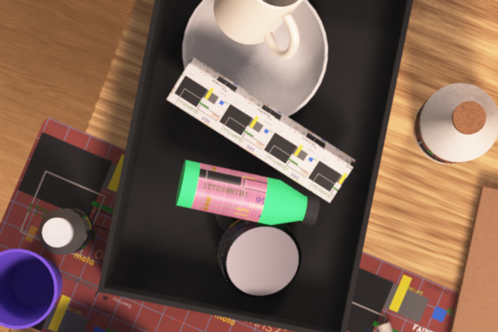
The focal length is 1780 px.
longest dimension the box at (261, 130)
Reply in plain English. It measures roughly 0.2m.
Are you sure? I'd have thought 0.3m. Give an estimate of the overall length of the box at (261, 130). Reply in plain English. Roughly 0.2m at its longest.
